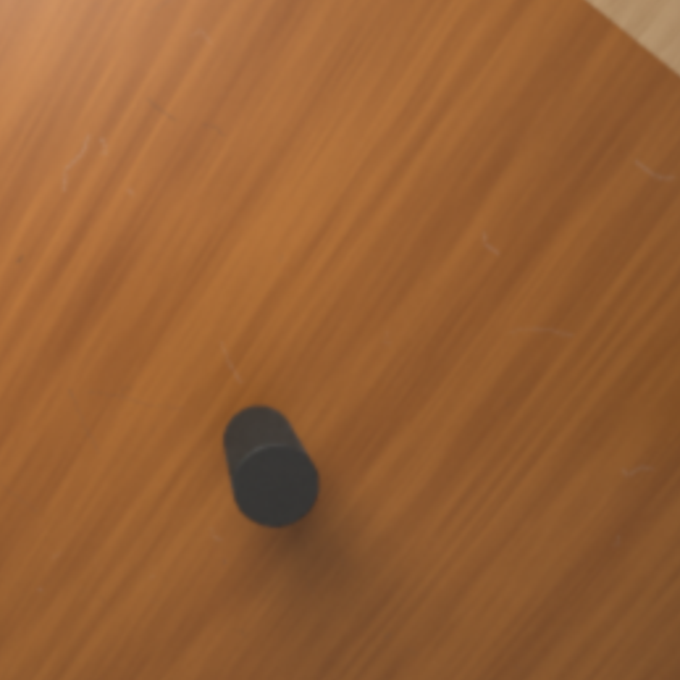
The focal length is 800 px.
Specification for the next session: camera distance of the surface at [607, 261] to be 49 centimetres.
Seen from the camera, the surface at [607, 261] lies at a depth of 31 centimetres.
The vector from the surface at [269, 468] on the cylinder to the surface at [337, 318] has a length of 8 centimetres.
